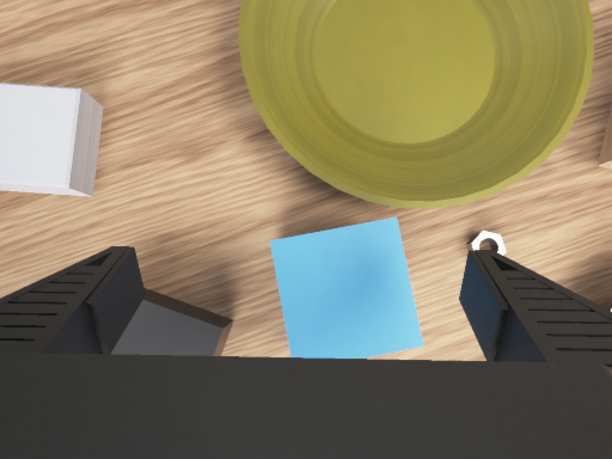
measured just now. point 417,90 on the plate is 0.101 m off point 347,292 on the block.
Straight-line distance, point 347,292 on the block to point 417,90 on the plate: 0.101 m.
